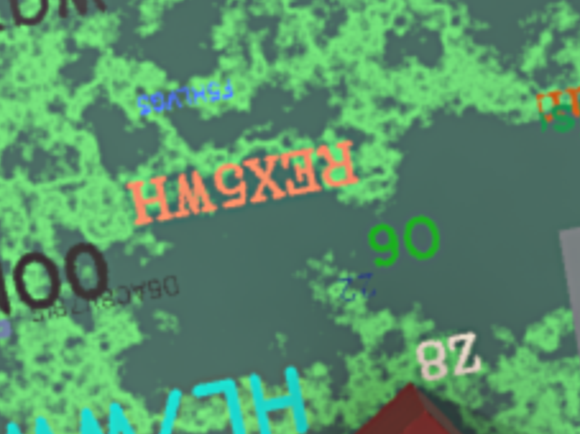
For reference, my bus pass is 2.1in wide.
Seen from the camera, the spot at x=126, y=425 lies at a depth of 11.7in.
